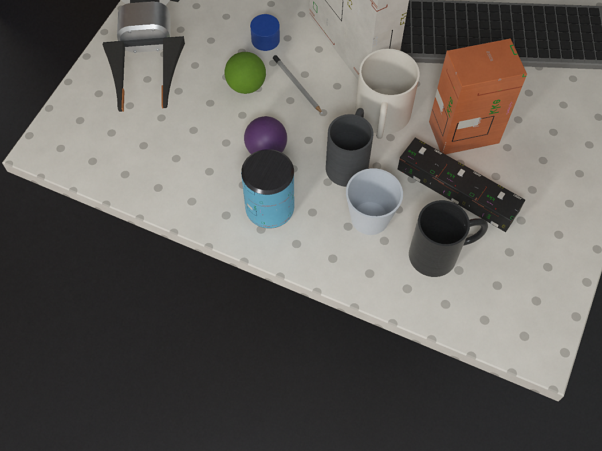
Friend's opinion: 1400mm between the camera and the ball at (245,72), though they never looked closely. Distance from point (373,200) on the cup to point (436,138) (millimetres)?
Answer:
154mm
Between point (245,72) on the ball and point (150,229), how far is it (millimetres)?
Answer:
286mm
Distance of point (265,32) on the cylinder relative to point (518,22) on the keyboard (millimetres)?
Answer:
432mm
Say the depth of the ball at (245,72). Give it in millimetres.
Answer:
1270mm
